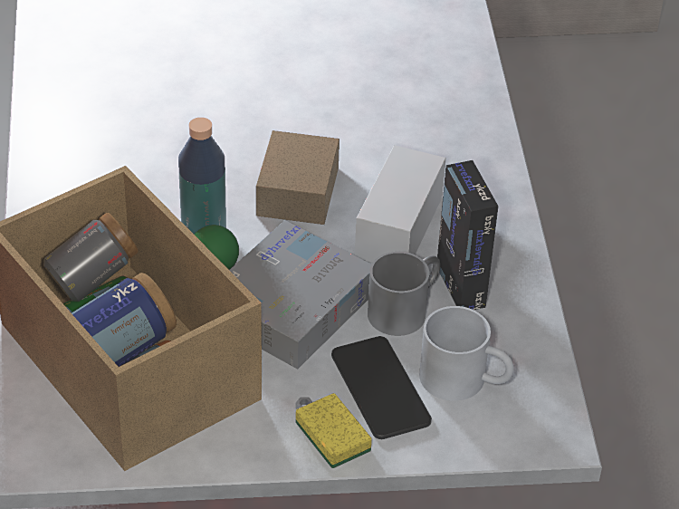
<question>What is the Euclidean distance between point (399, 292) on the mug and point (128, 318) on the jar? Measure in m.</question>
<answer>Roughly 0.35 meters.</answer>
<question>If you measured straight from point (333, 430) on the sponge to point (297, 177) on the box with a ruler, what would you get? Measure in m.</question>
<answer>I'd say 0.43 meters.</answer>
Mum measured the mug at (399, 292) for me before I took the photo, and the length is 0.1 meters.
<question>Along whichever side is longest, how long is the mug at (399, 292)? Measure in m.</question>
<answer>That's given as 0.1 meters.</answer>
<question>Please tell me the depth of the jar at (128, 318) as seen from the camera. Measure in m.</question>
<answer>2 meters.</answer>
